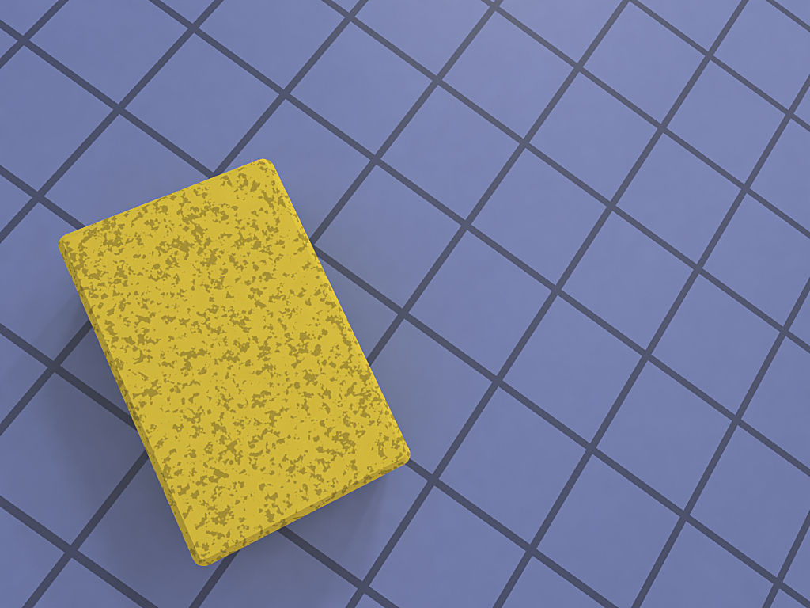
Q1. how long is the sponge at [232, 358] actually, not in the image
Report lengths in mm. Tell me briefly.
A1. Approximately 100 millimetres.

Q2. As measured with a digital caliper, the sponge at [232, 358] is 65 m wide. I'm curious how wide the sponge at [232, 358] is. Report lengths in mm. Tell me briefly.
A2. I think there's been a mix-up: it looks like 65 millimetres, not 65 m.

